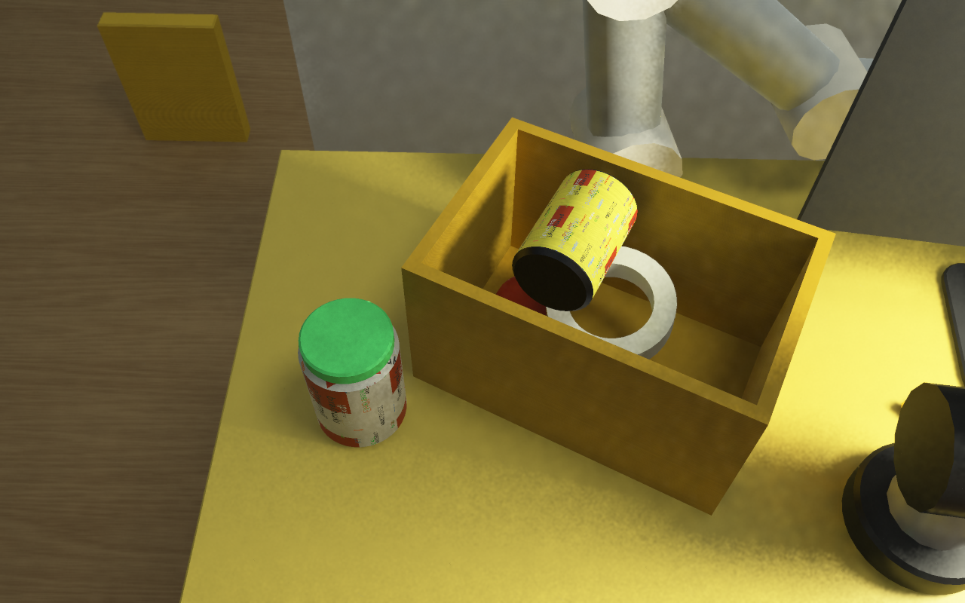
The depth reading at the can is 67 cm.
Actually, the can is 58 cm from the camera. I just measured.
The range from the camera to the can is 58 cm.
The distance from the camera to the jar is 57 cm.
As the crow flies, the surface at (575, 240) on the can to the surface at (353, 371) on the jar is 18 cm.
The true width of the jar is 7 cm.
